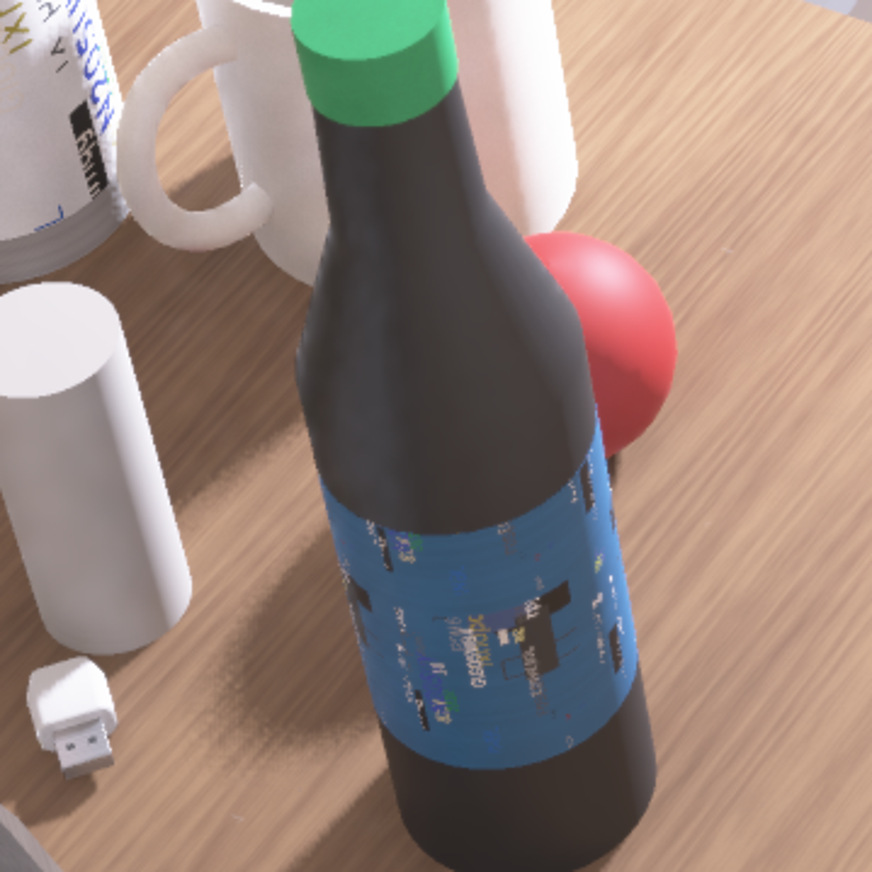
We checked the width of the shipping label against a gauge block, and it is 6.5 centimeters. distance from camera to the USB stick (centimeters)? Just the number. 101.8
